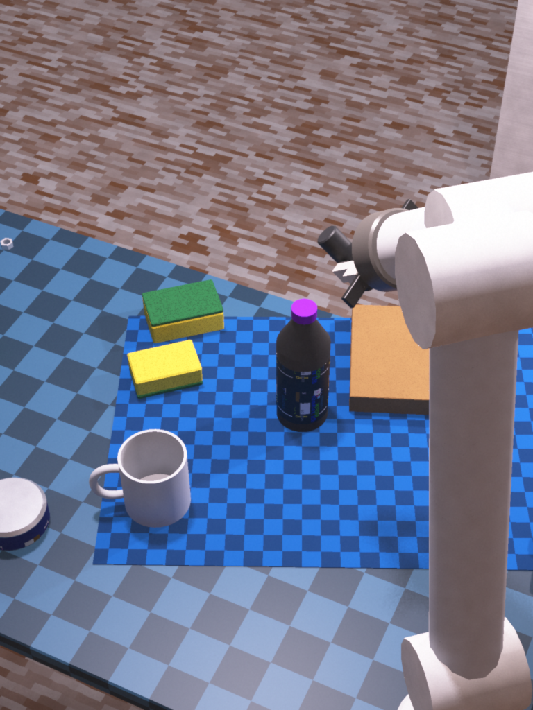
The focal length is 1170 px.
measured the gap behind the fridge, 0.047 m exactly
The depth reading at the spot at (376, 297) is 2.707 m.
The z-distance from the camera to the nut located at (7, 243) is 1.72 m.
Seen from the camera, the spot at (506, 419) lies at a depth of 0.894 m.
